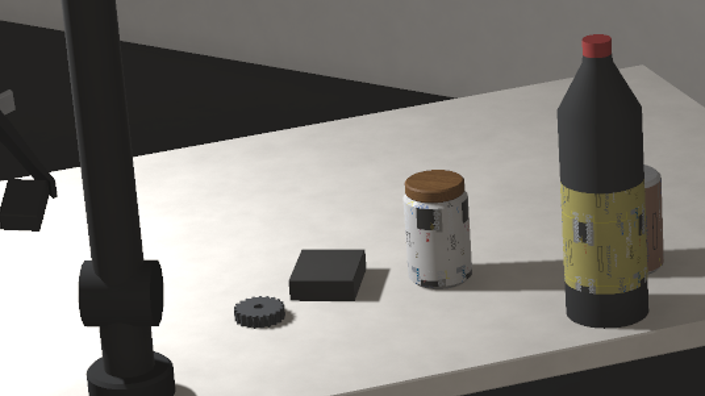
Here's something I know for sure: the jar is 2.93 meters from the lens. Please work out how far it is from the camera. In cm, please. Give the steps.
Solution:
Depth = 293.0 cm (given)
No estimate is needed, so the answer is 293.0 cm.
